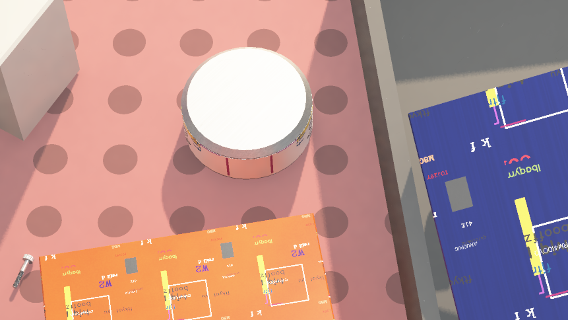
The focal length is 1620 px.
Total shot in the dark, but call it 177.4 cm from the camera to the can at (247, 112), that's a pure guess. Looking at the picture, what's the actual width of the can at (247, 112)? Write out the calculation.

Depth ~ 104.1 cm
Endpoints: (181, 113), (312, 113)
Size in pixels = 312 - 181 = 131 px
Physical size = depth * size in pixels / focal length = 104.1 * 131 / 1620 = 8.4 cm
